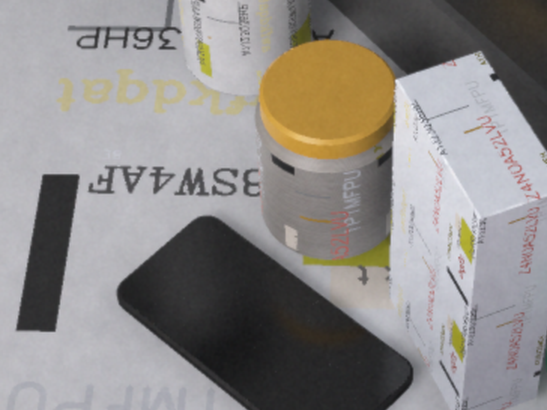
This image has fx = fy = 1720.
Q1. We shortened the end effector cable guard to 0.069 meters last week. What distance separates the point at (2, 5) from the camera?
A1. That's 1.034 meters.

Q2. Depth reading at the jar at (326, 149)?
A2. Looks like 0.836 meters.

